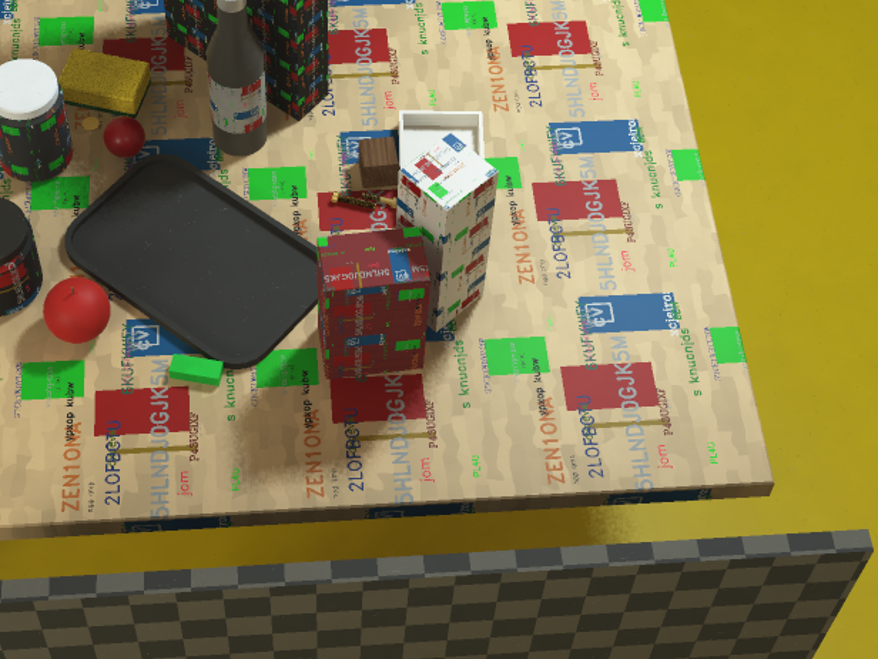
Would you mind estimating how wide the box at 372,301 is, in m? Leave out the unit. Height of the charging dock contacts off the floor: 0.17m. 0.1
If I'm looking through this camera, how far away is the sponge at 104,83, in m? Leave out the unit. 1.95
